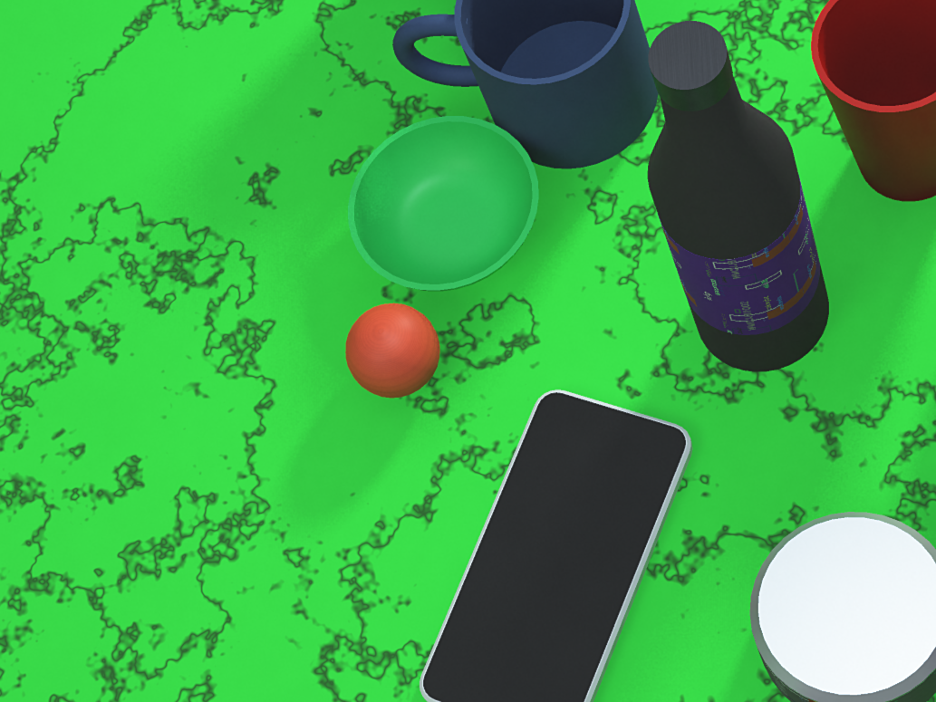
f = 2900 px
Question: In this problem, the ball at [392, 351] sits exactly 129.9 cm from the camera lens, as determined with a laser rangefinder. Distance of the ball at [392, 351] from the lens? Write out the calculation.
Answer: Distance = 129.9 cm, as given
There's nothing to calculate: the depth is 129.9 cm.
